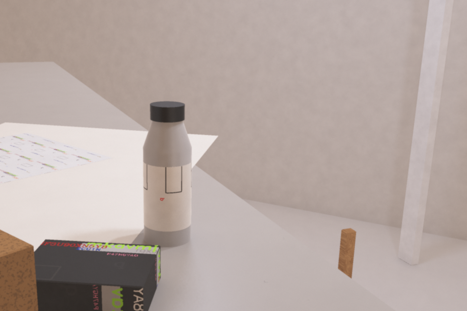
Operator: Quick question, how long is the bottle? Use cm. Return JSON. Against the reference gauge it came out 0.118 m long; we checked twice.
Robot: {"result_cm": 11.8}
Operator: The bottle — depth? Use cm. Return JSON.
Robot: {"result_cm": 47.6}
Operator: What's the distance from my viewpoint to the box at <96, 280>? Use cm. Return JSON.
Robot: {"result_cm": 37.6}
